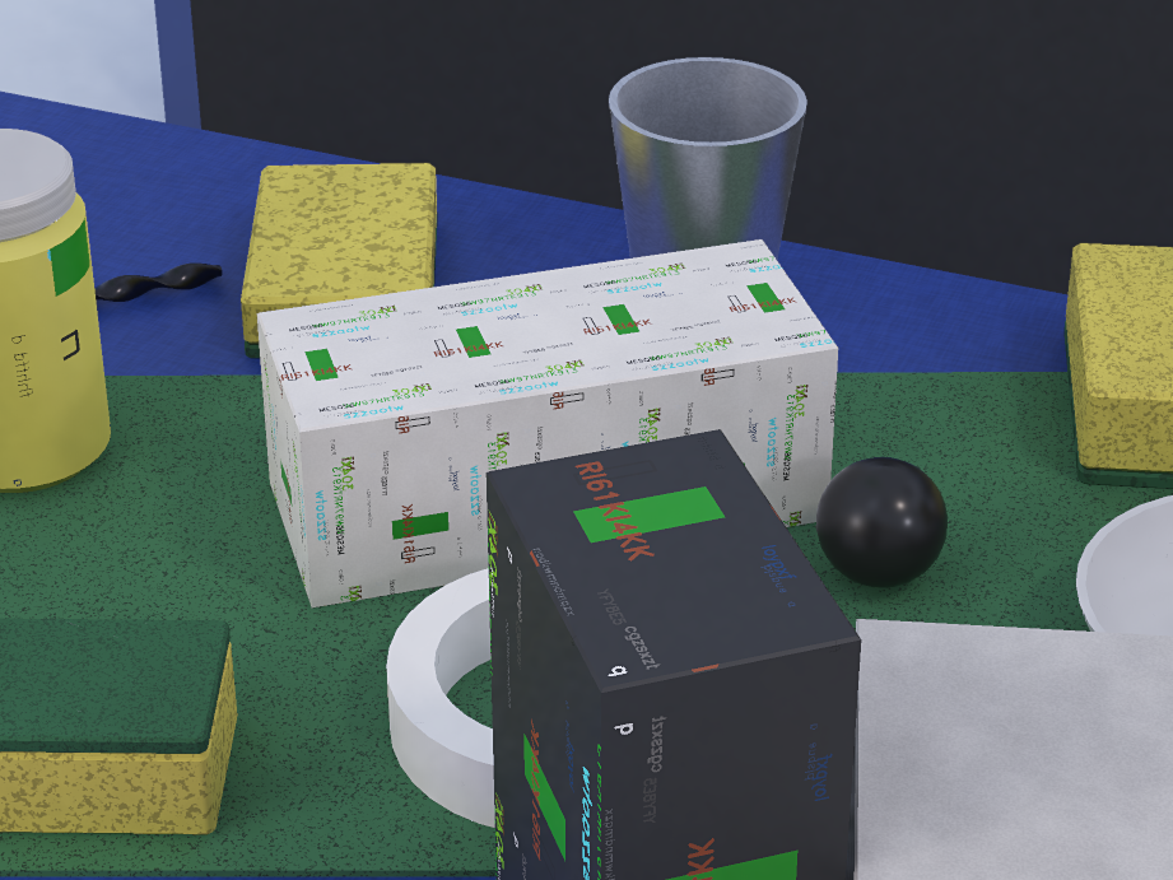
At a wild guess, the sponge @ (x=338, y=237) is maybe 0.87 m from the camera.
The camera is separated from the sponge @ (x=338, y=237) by 1.047 m.
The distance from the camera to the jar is 0.899 m.
